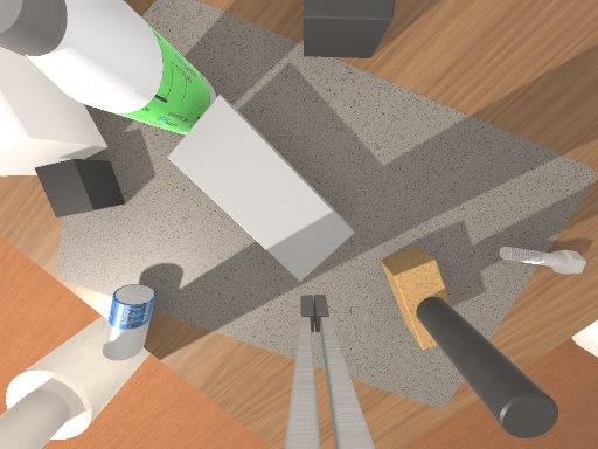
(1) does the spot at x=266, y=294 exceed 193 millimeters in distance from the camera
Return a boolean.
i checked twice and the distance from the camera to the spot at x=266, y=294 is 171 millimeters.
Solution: False.
